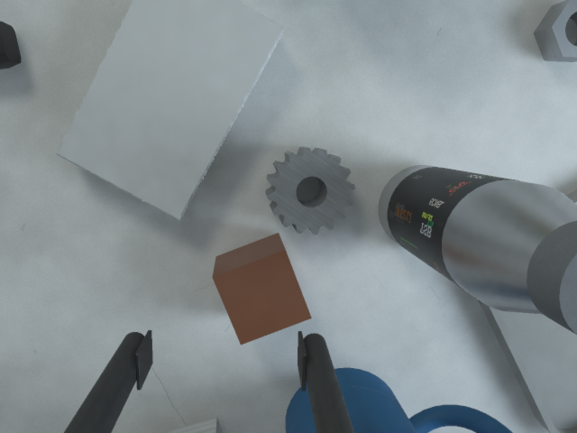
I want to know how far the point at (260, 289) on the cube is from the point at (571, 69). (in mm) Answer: 189 millimeters
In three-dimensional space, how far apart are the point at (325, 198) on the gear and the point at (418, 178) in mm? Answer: 43 millimeters
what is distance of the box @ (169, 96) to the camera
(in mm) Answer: 196 millimeters
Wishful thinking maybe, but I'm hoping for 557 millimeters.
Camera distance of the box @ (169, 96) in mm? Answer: 196 millimeters
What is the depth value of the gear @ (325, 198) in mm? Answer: 215 millimeters
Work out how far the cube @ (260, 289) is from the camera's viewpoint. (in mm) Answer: 203 millimeters
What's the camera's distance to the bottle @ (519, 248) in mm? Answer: 134 millimeters
